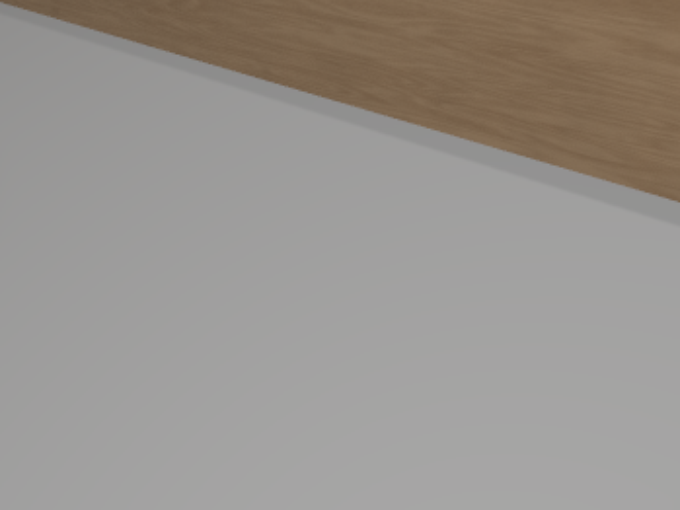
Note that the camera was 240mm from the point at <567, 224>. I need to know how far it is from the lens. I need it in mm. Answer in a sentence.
You said it's 240mm.
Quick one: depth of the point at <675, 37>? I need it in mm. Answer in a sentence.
It's 390mm away.
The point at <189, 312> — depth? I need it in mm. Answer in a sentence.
The depth is 234mm.
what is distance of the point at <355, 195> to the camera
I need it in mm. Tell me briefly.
271mm.
